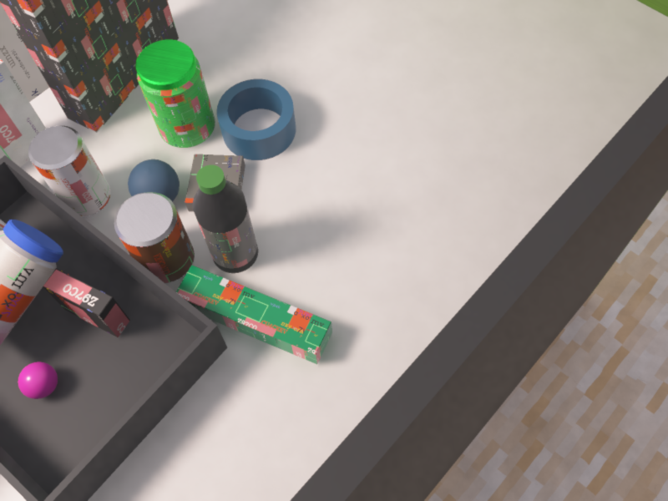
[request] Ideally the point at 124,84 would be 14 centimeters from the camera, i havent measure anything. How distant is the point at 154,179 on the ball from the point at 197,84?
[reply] 13.5 centimeters
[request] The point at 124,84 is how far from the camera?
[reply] 102.9 centimeters
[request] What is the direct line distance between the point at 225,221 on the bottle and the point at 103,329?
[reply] 22.1 centimeters
